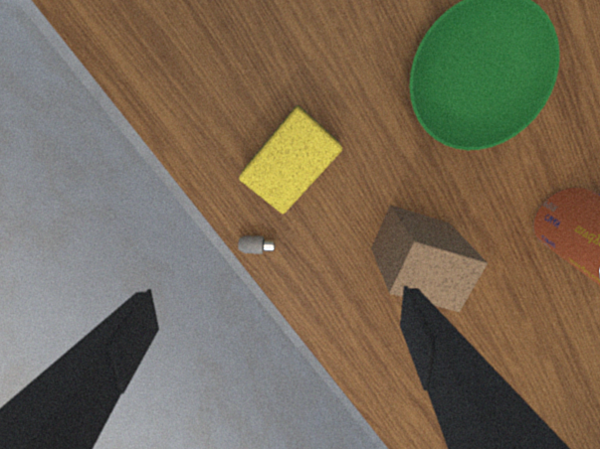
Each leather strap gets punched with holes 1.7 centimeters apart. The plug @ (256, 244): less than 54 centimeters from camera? Yes
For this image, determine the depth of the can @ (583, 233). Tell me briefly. 35 centimeters from the camera.
